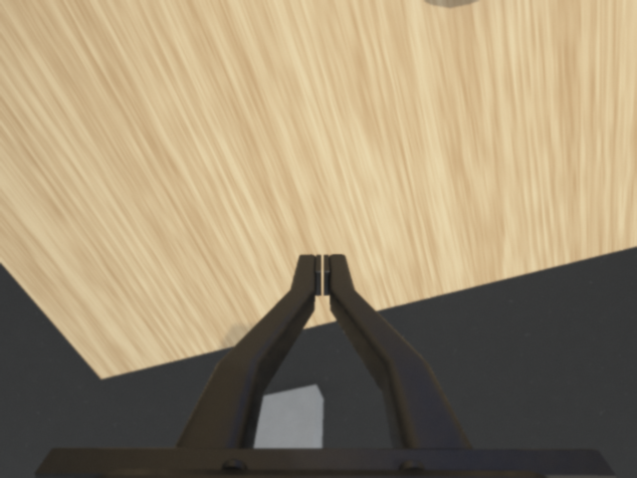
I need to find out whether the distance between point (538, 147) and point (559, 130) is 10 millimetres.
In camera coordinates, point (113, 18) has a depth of 200 millimetres.
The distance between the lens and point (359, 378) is 1561 millimetres.
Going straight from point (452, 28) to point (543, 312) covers 1463 millimetres.
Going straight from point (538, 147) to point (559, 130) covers 14 millimetres.
